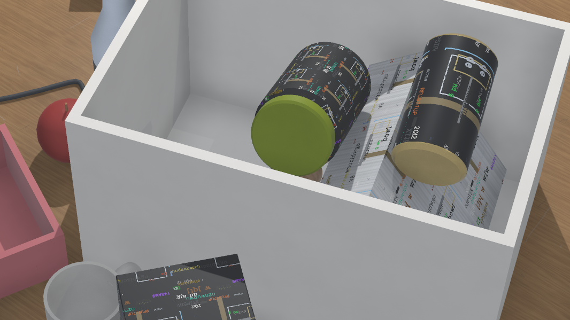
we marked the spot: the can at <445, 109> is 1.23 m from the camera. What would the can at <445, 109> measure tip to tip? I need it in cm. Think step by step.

Distance ≈ 123.0 cm (from the question)
Opposite edges: (423, 182), (466, 35)
Apparent size = sqrt((466 - 423)^2 + (182 - 35)^2) = 153 px
Focal length ≈ 1420 px
Real size = distance * apparent size / focal length = 123.0 * 153 / 1420 = 13.3 cm
